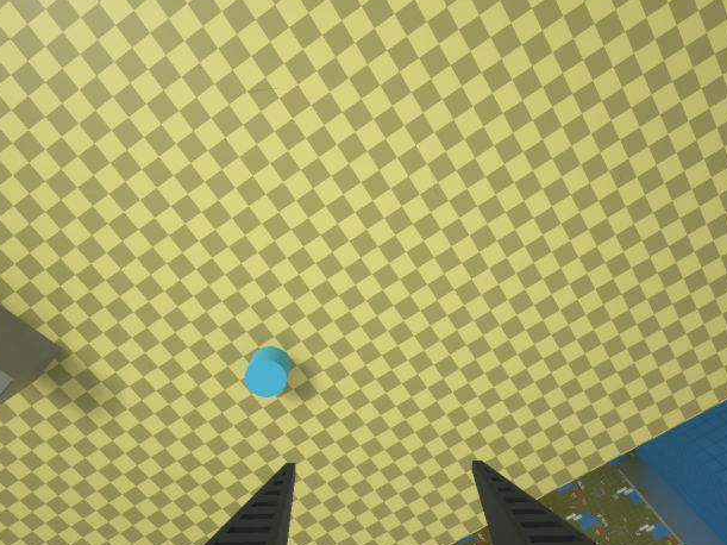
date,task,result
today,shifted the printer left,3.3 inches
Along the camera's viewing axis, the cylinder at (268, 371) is 12.4 inches out.
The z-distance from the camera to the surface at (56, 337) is 12.9 inches.
